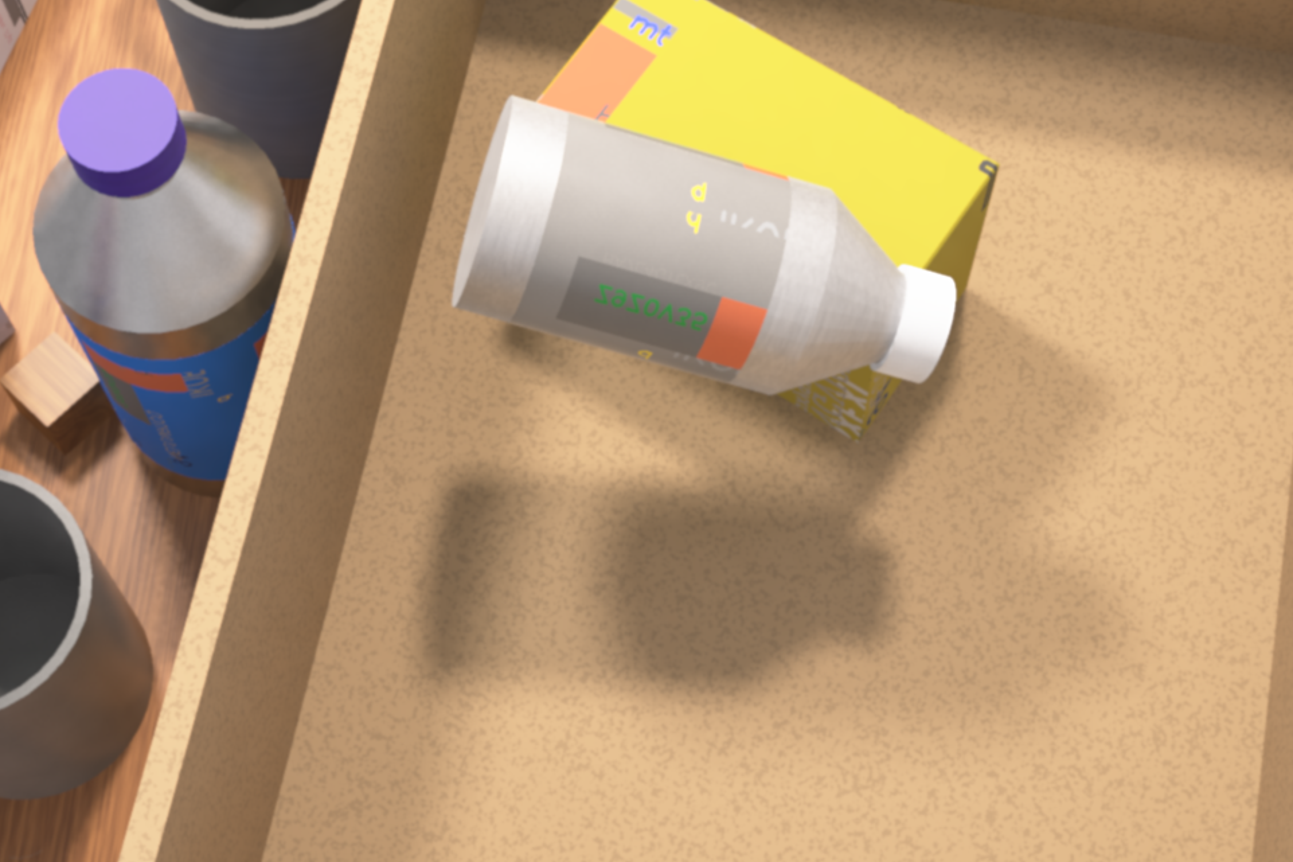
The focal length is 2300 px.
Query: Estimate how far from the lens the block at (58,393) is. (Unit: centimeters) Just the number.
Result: 71
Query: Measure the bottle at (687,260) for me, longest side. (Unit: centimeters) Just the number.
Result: 13.1
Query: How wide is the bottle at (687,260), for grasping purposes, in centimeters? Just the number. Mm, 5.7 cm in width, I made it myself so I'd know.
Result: 5.7
